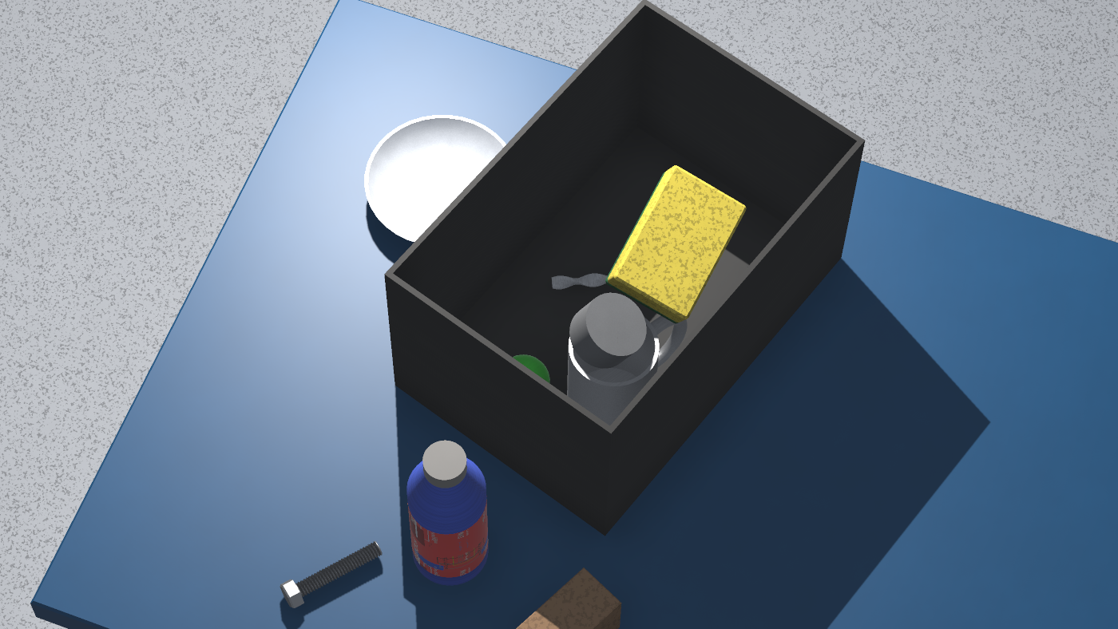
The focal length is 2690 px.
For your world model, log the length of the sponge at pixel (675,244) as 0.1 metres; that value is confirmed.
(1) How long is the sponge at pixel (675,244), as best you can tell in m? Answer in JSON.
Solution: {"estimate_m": 0.1}
